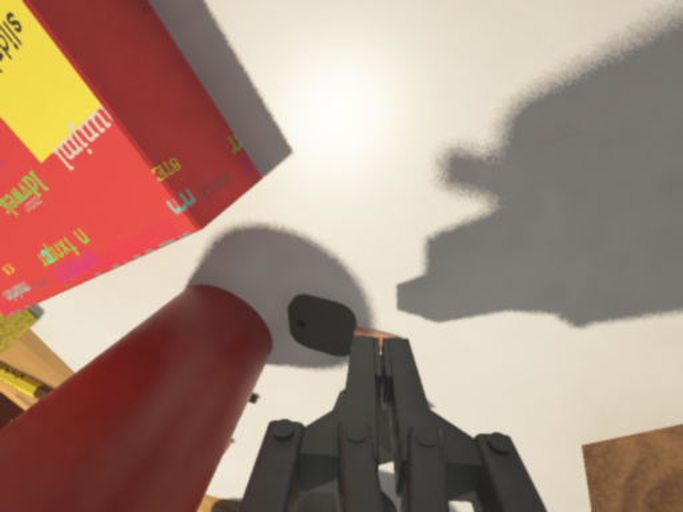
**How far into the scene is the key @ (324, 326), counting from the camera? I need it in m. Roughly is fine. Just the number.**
0.14

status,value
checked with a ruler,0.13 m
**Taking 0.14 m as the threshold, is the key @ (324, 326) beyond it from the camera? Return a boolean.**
false

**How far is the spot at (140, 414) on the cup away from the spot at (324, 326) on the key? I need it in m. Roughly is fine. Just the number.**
0.06

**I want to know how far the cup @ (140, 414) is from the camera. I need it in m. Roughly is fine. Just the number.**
0.1

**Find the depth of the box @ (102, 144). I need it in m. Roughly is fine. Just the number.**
0.08

